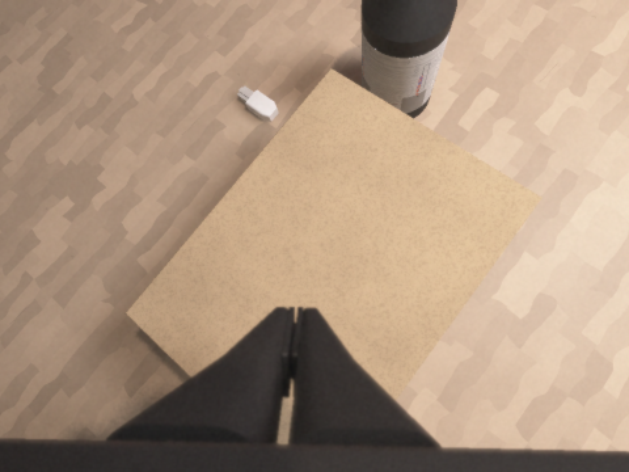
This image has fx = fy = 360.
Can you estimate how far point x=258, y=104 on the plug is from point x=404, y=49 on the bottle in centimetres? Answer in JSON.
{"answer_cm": 15}
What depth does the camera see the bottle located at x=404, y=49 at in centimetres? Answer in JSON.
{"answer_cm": 23.7}
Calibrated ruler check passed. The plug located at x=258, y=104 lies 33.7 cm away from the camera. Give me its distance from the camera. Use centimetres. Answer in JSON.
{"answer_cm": 33.7}
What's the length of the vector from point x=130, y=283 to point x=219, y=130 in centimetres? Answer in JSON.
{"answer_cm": 16.7}
